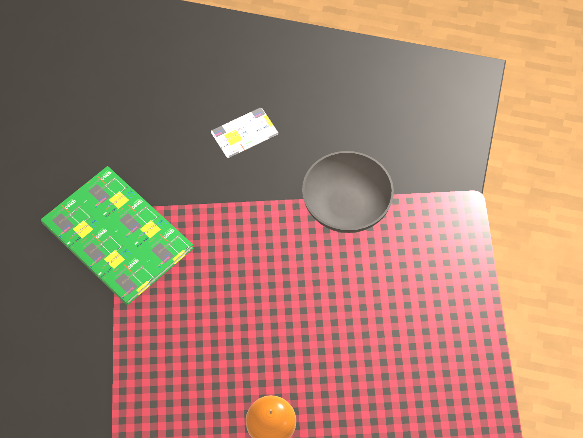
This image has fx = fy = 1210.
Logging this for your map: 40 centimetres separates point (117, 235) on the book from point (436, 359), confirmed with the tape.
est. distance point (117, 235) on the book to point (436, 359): 40 centimetres
